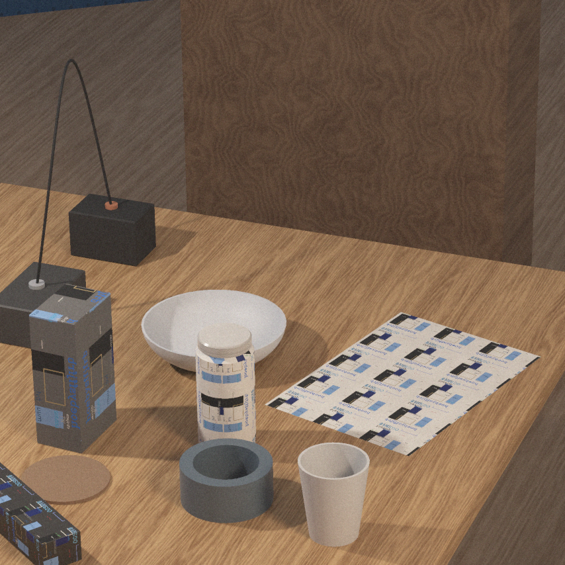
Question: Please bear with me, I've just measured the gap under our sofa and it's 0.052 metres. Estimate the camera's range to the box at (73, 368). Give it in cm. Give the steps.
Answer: Real size ~ 19.9 cm
Edge pixels: (68, 284), (77, 452)
Size in the image = sqrt((77 - 68)**2 + (452 - 284)**2) = 168 px
Focal length ~ 2490 px
Distance = focal length * real size / size in the image = 2490 * 19.9 / 168 = 294.9 cm
